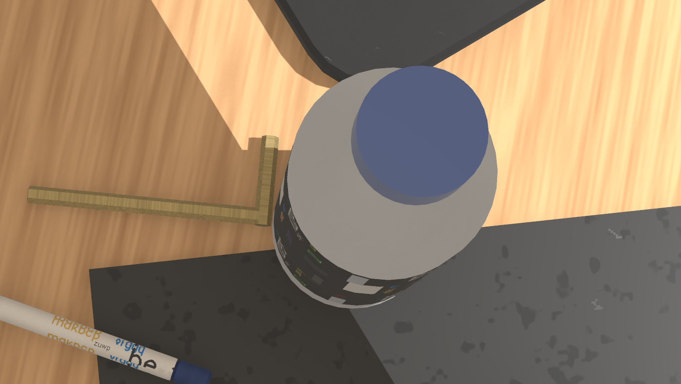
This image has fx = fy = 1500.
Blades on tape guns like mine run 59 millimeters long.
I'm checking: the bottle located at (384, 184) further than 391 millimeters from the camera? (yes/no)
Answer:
No.
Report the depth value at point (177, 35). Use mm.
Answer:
516 millimeters.
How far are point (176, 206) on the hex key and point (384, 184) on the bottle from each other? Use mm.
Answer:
178 millimeters.
